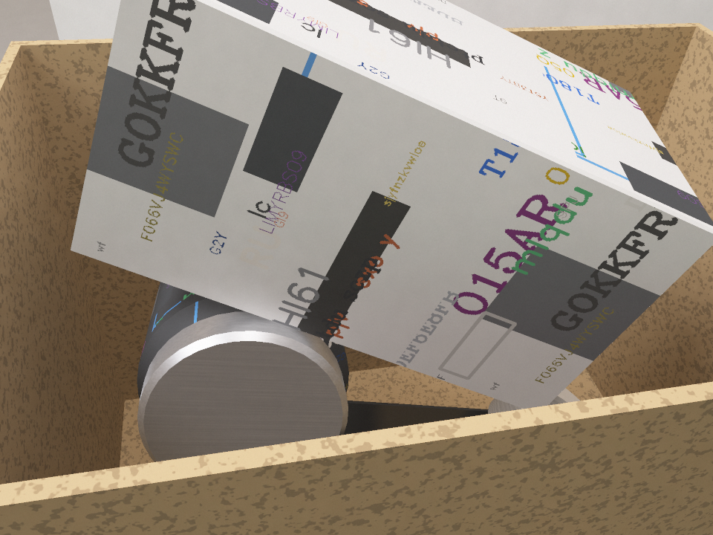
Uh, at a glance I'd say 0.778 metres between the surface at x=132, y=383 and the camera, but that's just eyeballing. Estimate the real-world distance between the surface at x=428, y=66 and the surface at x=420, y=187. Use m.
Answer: 0.03
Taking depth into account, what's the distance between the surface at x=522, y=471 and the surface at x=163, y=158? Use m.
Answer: 0.109
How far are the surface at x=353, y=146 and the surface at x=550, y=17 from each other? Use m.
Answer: 0.529
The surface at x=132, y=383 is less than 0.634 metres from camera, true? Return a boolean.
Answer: True
